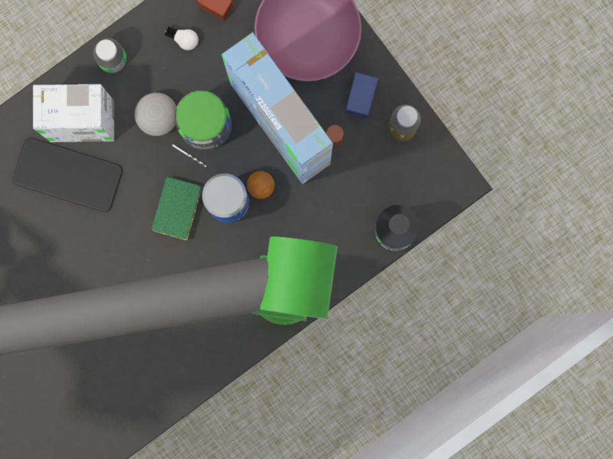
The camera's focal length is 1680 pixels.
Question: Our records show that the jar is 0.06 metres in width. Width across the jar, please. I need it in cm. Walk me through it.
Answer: Actual size = 6.0 cm, as given
No estimate is needed, so the answer is 6.0 cm.
